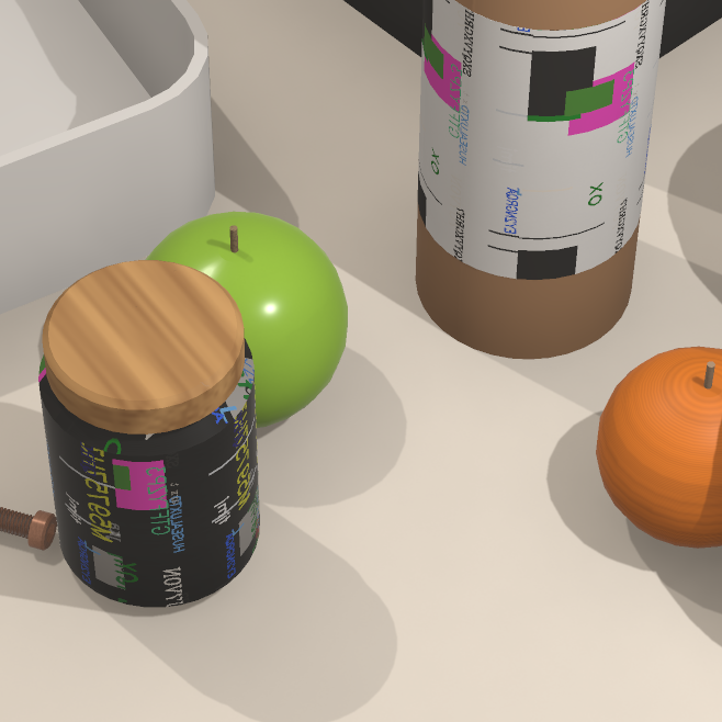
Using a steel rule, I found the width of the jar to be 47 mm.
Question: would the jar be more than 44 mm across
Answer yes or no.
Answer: Yes.

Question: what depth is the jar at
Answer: 591 mm.

